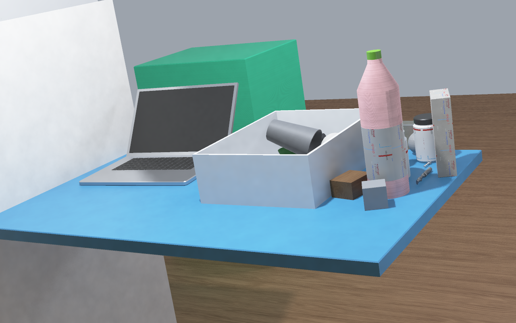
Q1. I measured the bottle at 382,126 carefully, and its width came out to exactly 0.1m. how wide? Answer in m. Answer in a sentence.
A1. The physical width of the bottle at 382,126 comes out to 0.1m.

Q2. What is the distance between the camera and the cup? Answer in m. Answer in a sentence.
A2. The distance from the camera to the cup is 1.99m.

